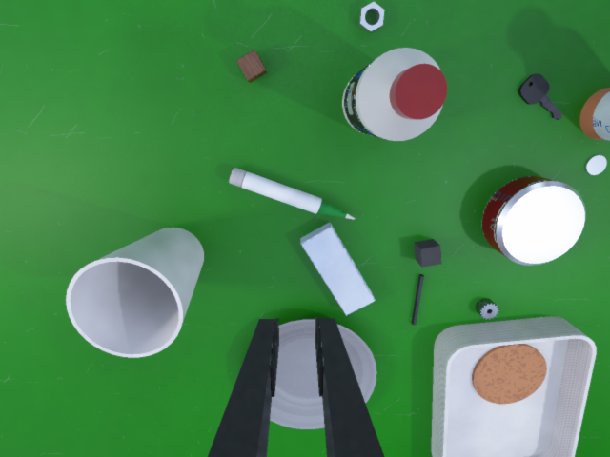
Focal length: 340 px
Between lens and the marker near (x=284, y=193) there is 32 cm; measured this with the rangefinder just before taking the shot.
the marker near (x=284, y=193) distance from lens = 32 cm.
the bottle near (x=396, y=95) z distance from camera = 19 cm.
